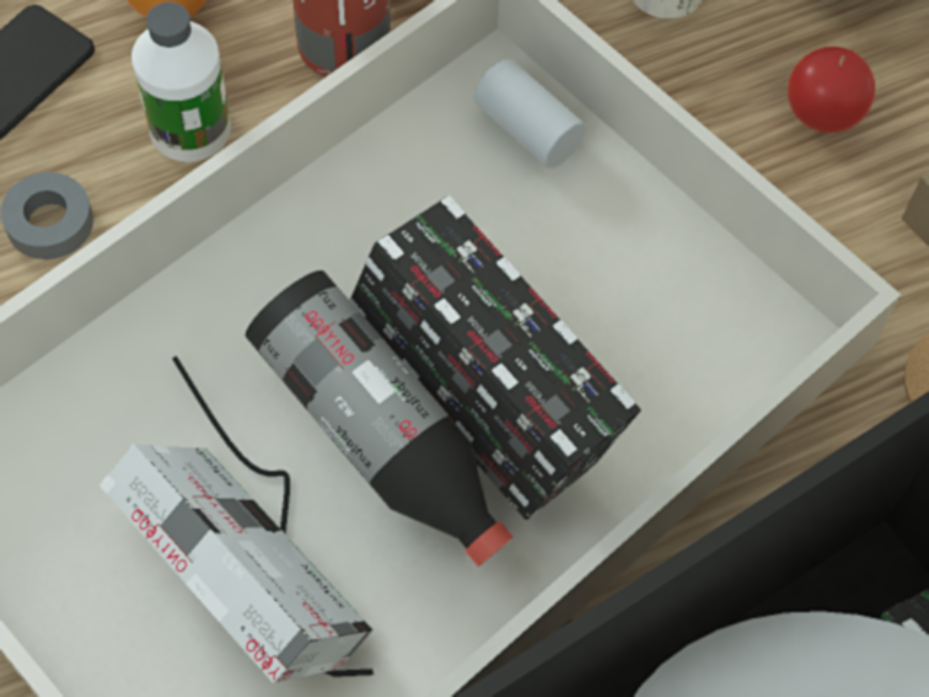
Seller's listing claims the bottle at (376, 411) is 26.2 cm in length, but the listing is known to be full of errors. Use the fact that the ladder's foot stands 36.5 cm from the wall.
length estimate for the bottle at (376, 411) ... 21.2 cm.
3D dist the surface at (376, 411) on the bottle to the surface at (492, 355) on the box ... 8.1 cm.
